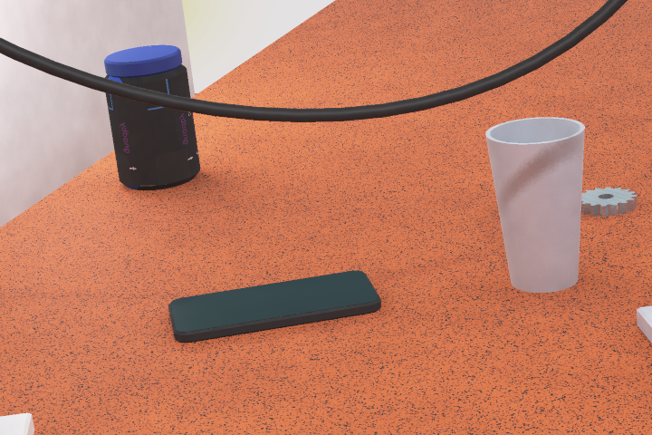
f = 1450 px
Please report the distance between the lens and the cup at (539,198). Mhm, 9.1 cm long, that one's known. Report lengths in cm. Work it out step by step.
True size = 9.1 cm (from the question)
Opposite edges: (535, 118), (535, 292)
Size in pixels = 292 - 118 = 174 px
Distance from the camera = focal length * true size / size in pixels = 1450 * 9.1 / 174 = 75.8 cm
